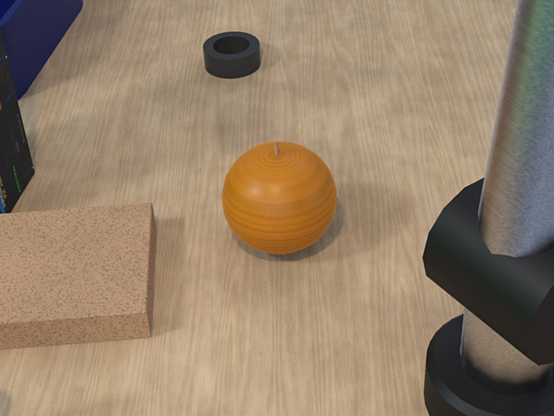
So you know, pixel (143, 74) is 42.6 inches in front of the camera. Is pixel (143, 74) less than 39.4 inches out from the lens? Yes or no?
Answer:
No
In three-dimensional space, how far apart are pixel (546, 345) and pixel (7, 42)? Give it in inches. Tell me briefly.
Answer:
25.7 inches
